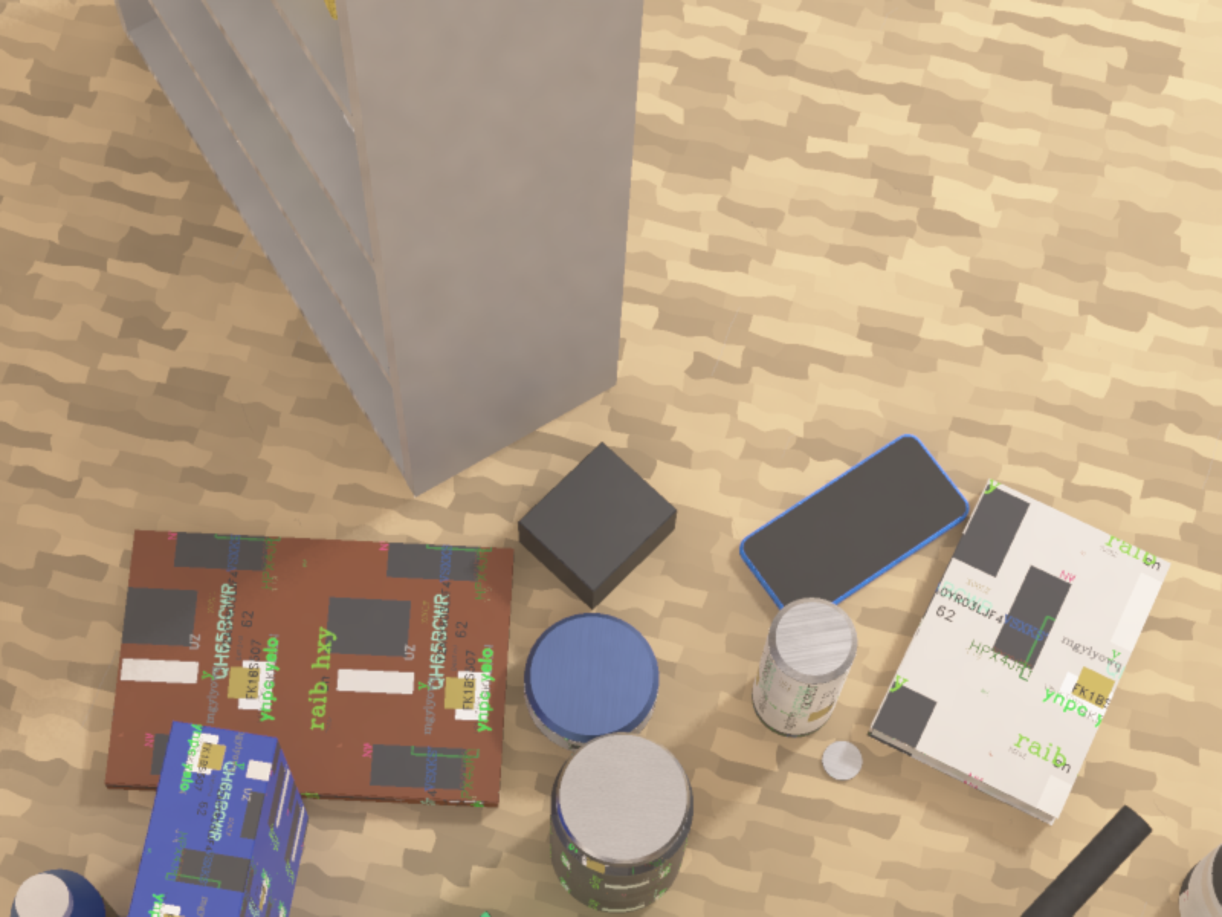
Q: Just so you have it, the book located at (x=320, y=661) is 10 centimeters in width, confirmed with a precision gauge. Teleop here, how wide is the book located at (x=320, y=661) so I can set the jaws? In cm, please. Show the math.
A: Physical span: about 10.0 cm (as stated)
So the width is 10.0 cm.
